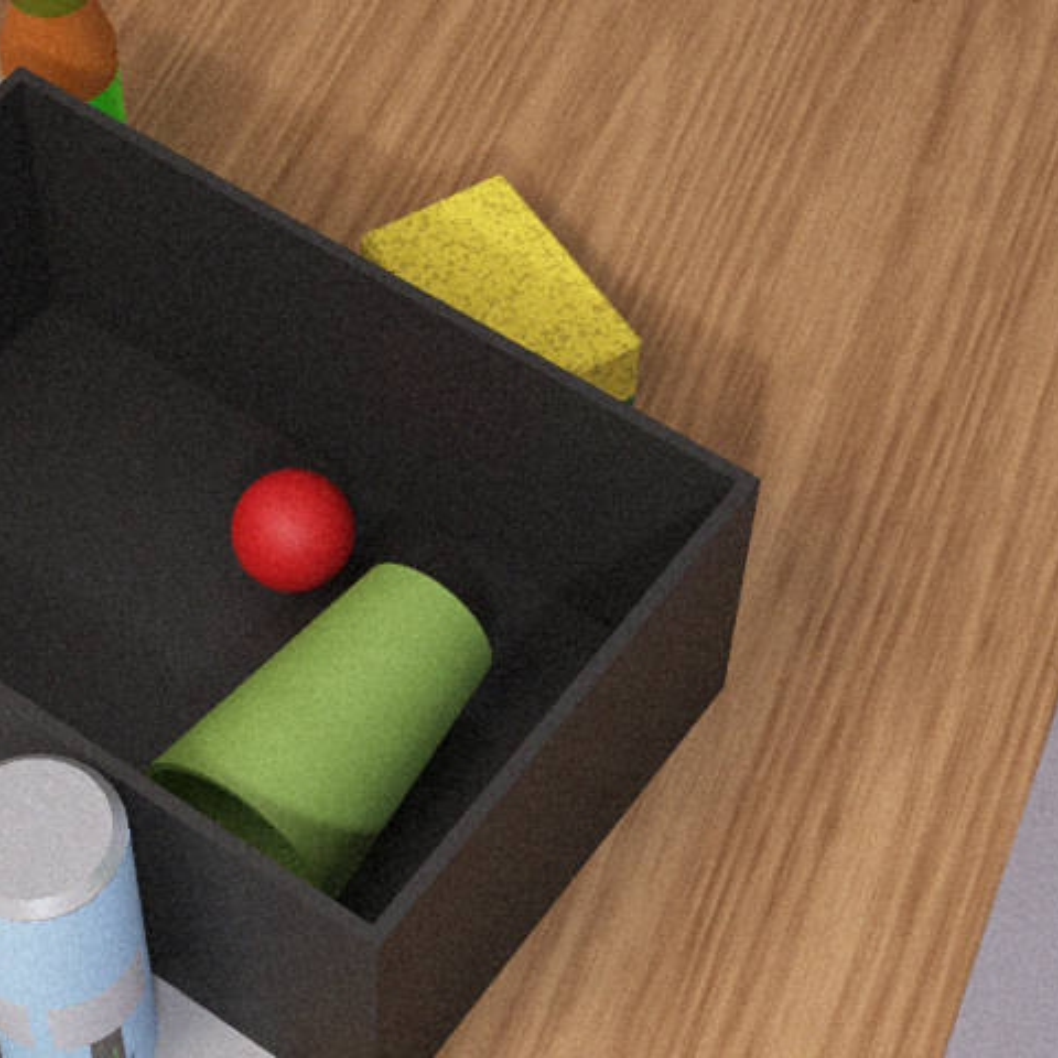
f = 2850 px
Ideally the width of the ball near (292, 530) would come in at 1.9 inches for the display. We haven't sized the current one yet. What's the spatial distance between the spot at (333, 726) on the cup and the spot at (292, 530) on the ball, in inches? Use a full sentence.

The segment joining the spot at (333, 726) on the cup and the spot at (292, 530) on the ball has a length of 3.9 inches.

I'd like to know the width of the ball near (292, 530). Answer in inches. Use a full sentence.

The width of the ball near (292, 530) is 1.6 inches.

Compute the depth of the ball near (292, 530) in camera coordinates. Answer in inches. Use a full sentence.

The distance between the lens and the ball near (292, 530) is 37.9 inches.

